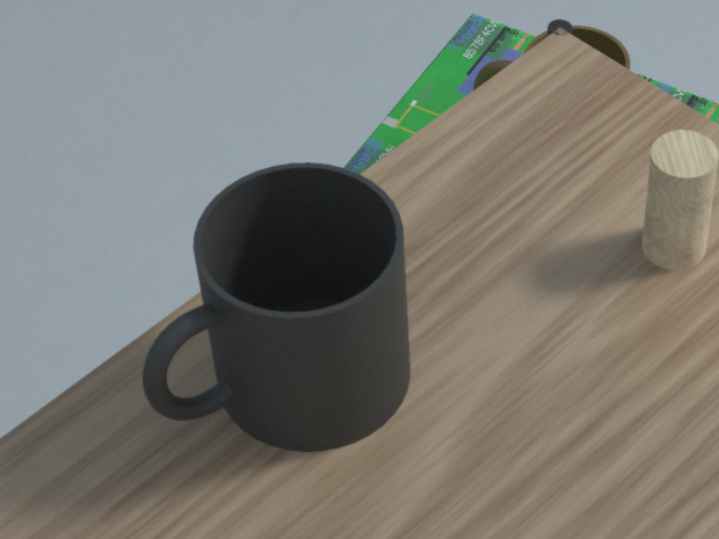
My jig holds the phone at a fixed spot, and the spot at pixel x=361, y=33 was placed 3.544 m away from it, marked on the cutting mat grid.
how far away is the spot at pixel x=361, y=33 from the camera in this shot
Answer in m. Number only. 3.544
